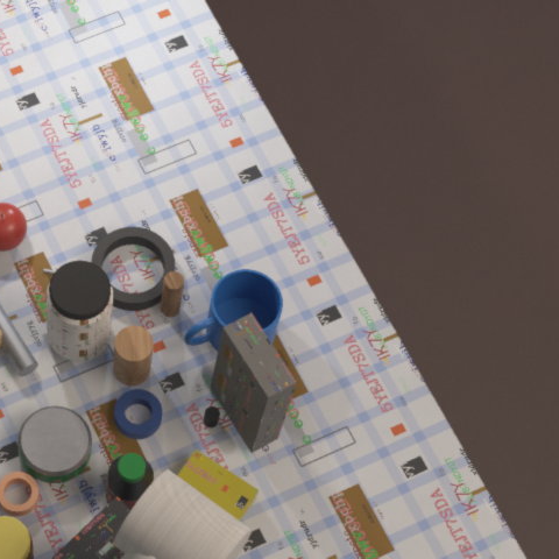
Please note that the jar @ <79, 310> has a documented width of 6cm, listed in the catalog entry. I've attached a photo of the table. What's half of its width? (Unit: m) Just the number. 0.03
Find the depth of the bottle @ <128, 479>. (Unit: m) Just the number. 1.56
